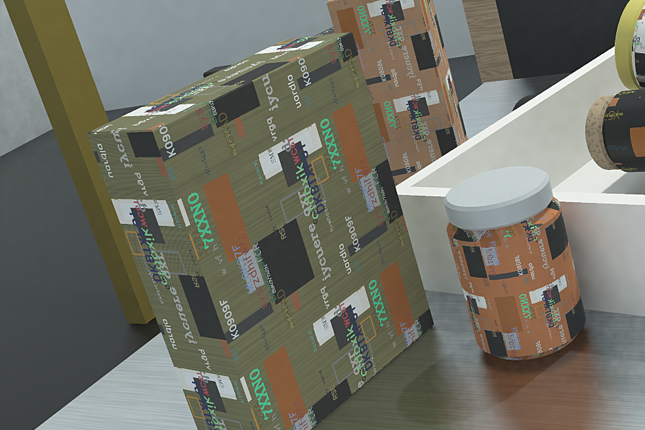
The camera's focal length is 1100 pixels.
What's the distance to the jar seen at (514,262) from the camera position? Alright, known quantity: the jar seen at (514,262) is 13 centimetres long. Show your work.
True size ≈ 13.0 cm (your figure)
Edges: (491, 170), (538, 357)
Apparent size = √((538 - 491)² + (357 - 170)²) = 193 px
Depth = focal length × true size / apparent size = 1100 × 13.0 / 193 = 74.1 cm
